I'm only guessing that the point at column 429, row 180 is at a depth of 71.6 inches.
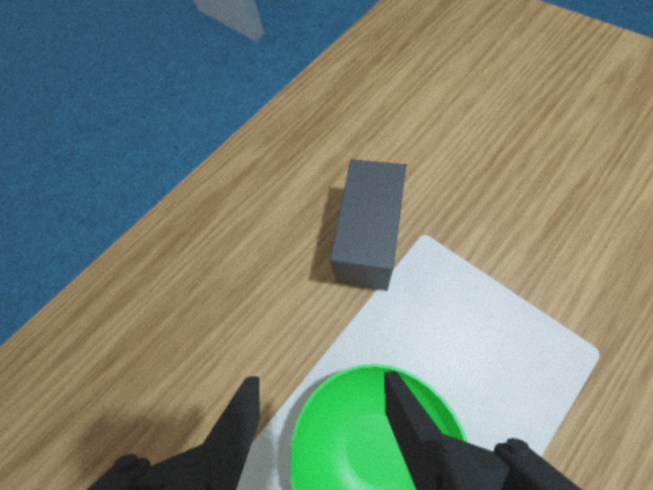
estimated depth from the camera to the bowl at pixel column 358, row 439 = 13 inches
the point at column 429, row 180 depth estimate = 17.2 inches
